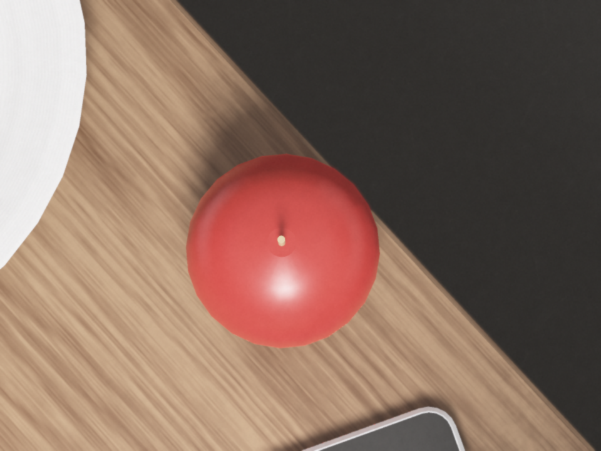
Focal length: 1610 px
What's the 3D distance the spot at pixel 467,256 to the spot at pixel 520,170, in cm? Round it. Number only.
10
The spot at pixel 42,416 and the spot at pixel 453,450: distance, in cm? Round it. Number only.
16
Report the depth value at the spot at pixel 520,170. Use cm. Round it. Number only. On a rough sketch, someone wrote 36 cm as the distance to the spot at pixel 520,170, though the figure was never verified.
154
